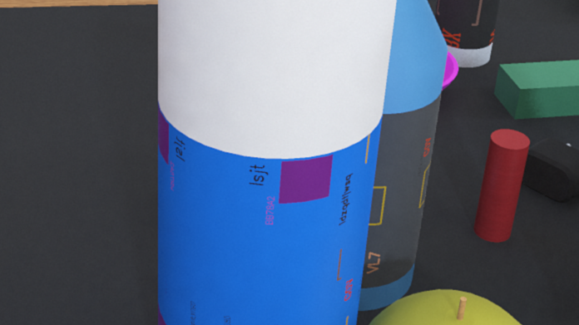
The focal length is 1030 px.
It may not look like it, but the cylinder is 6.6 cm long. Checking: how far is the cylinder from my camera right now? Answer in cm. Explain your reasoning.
True size ≈ 6.6 cm (given)
Edges: (490, 241), (512, 129)
Apparent size = sqrt((512 - 490)^2 + (241 - 129)^2) = 114 px
Depth = focal length * true size / apparent size = 1030 * 6.6 / 114 = 59.6 cm
